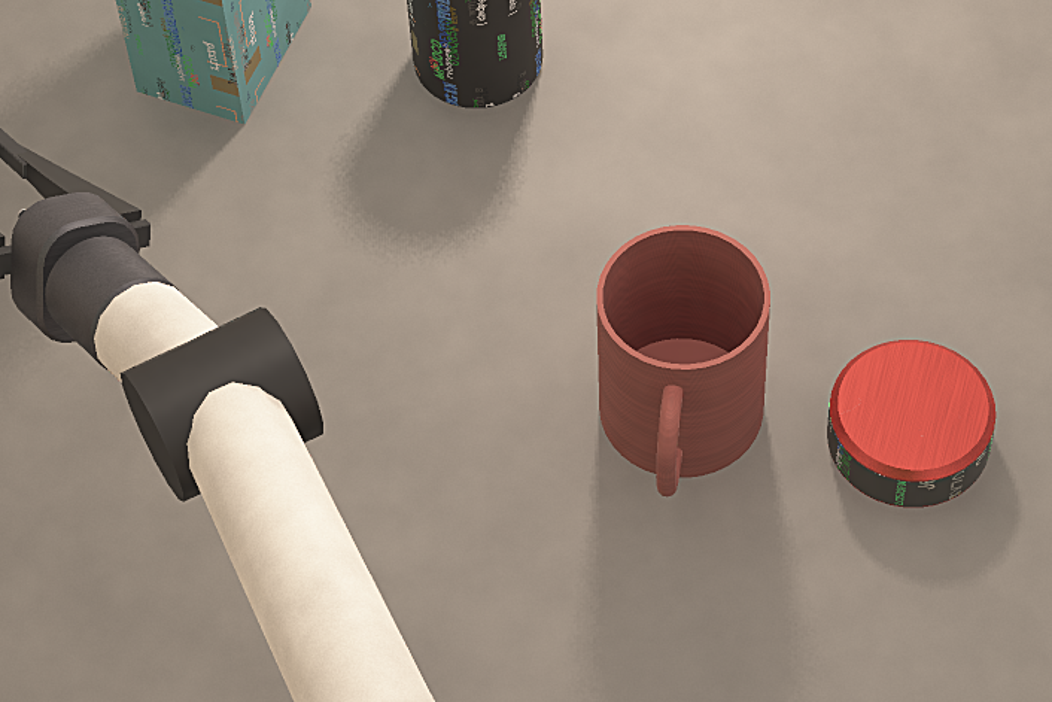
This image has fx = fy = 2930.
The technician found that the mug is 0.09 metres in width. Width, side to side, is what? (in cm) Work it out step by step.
Physical span ~ 9.0 cm, as given
No estimate is needed, so the answer is 9.0 cm.
